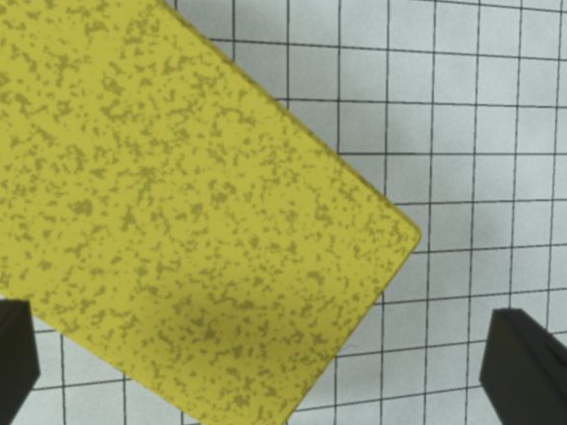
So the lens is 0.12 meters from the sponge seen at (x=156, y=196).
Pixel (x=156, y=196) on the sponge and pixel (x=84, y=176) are 0.015 meters apart.
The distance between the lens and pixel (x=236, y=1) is 0.152 meters.
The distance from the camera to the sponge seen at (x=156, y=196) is 0.12 meters.
